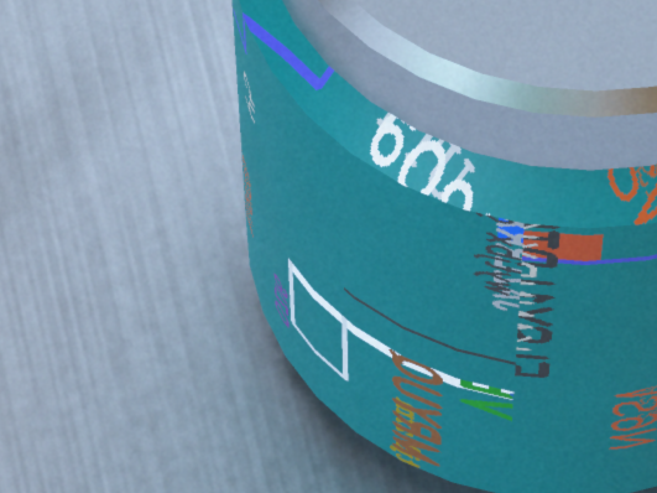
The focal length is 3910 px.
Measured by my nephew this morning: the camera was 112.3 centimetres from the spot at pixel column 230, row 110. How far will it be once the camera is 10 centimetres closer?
102.3 centimetres
